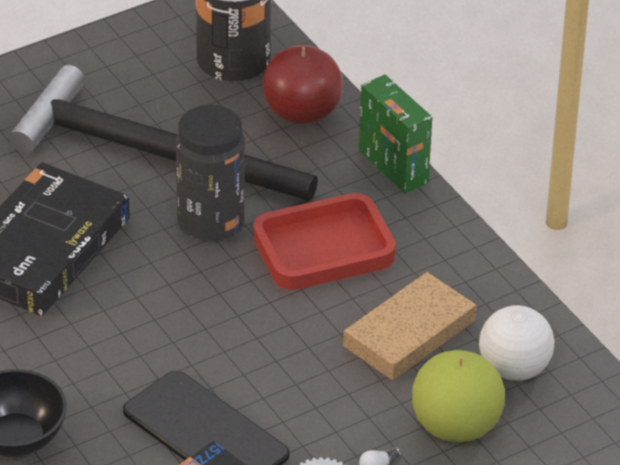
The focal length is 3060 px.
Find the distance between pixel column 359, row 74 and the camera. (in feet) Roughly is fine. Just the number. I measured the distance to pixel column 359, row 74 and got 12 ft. 12
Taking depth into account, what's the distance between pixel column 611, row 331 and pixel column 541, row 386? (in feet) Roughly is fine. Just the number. 3
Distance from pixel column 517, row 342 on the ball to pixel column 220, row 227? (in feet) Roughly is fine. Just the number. 1
